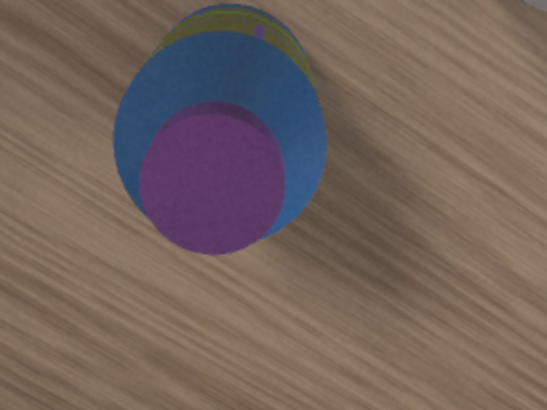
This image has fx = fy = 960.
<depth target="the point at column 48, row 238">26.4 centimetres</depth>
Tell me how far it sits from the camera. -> From what you told me, 26.4 centimetres.
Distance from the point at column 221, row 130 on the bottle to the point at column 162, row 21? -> It comes to 9.6 centimetres.
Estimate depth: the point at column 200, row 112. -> That's 16.1 centimetres.
